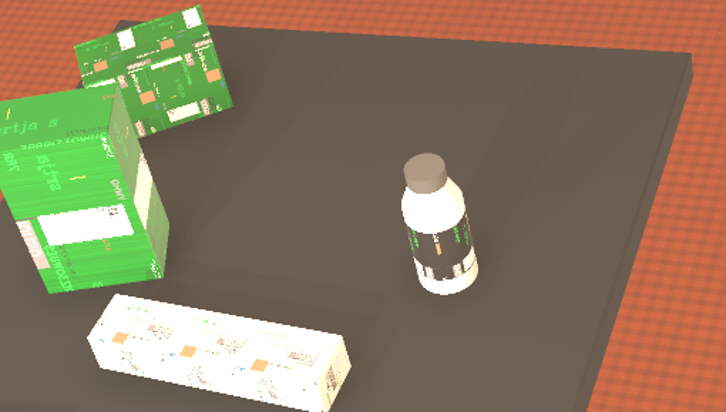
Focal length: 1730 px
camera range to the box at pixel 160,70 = 1.49 m.
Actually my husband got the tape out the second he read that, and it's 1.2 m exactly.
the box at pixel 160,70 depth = 1.2 m.
